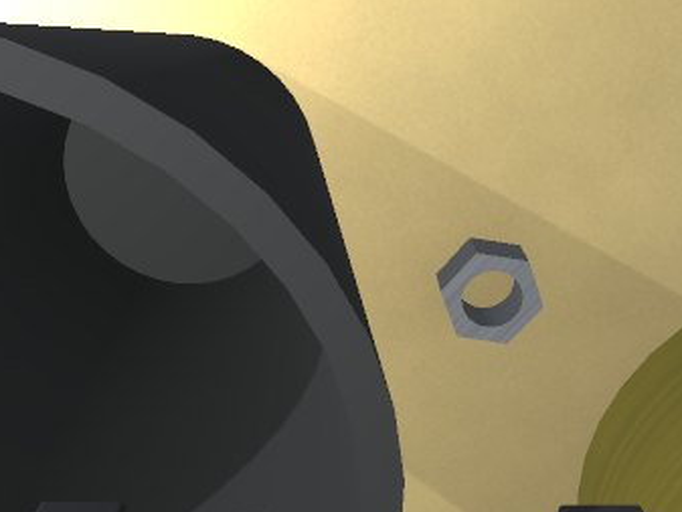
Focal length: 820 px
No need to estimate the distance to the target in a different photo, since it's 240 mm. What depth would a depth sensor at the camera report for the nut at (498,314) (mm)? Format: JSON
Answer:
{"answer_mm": 148}
